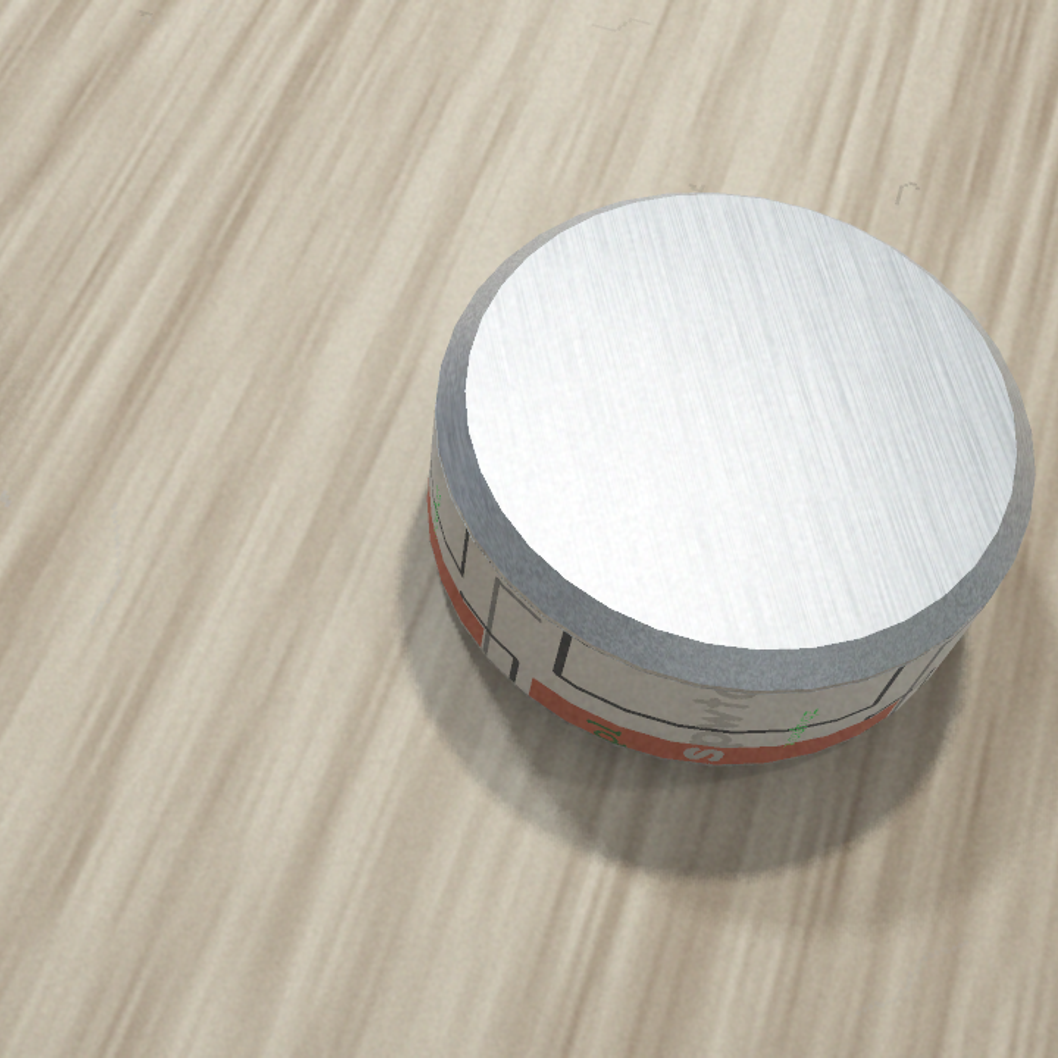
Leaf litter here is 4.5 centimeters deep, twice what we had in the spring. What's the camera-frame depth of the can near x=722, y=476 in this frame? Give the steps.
Real size ~ 8.2 cm
Edge pixels: (433, 444), (1029, 518)
Size in pixels = sqrt((1029 - 433)**2 + (518 - 444)**2) = 601 px
Focal length ~ 1580 px
Depth = focal length * real size / size in pixels = 1580 * 8.2 / 601 = 21.6 cm
